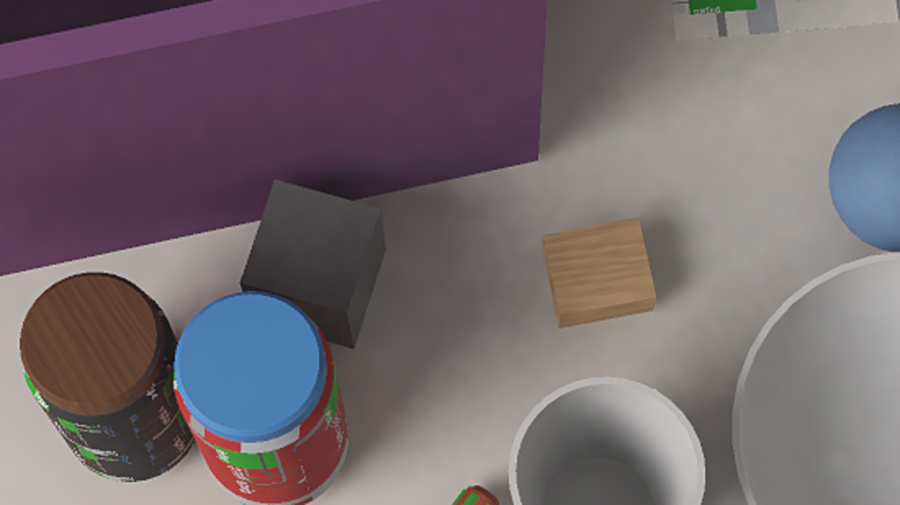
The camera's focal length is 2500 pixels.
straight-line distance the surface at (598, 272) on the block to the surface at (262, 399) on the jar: 19.9 centimeters
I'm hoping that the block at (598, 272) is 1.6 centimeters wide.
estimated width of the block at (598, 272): 4.5 centimeters
